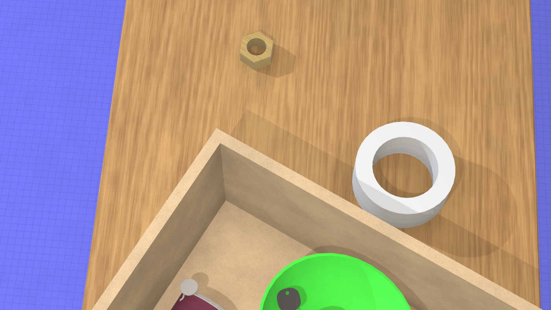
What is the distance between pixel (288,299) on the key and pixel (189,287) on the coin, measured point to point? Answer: A string stretched from pixel (288,299) on the key to pixel (189,287) on the coin would measure 12.3 cm.
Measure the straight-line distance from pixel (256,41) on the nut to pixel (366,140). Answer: The vector from pixel (256,41) on the nut to pixel (366,140) has a length of 20.2 cm.
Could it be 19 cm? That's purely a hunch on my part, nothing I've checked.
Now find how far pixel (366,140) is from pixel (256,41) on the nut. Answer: A straight line from pixel (256,41) on the nut to pixel (366,140) would be 20.2 cm long.
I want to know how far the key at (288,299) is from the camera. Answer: The camera sees the key at (288,299) at a depth of 106.2 cm.
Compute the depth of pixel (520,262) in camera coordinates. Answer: Along the camera's viewing axis, pixel (520,262) is 120.8 cm out.
